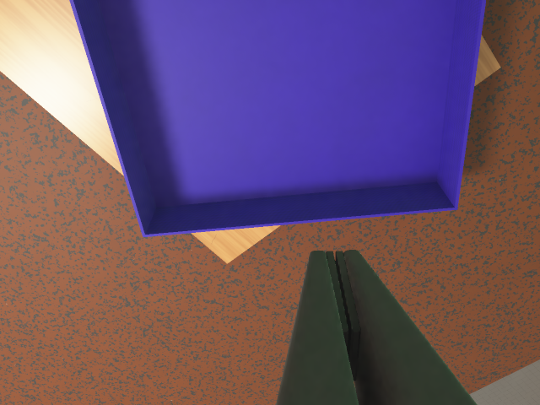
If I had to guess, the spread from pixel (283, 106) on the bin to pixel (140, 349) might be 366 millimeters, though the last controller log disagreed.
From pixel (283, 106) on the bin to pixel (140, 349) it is 370 millimeters.
